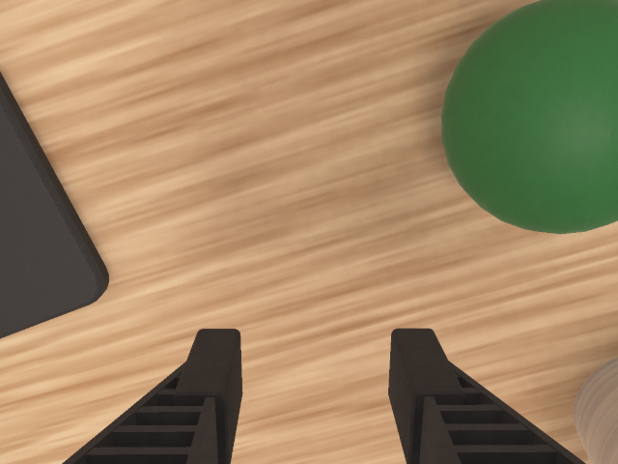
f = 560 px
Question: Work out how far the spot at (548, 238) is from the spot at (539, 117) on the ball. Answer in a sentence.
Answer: A string stretched from the spot at (539, 117) on the ball to the spot at (548, 238) would measure 3.4 inches.

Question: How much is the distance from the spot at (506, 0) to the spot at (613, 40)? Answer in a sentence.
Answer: The distance from the spot at (506, 0) to the spot at (613, 40) is 2.4 inches.

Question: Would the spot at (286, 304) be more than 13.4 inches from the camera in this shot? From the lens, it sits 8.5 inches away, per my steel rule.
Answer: no

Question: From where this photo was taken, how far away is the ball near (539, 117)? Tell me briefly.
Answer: The ball near (539, 117) is at a depth of 5.2 inches.

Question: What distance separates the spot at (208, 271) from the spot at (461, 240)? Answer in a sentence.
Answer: Taking depth into account, the spot at (208, 271) and the spot at (461, 240) are 3.8 inches apart.

